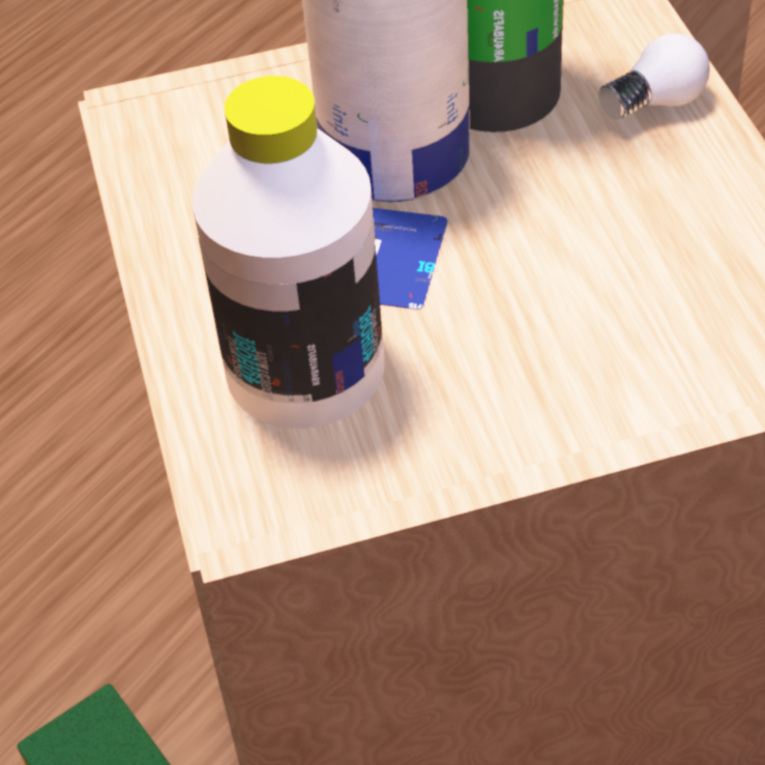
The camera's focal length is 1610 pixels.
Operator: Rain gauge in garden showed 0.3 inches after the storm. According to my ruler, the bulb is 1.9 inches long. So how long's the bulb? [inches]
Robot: Based on your figure, 1.9 inches.
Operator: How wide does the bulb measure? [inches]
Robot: 1 inch
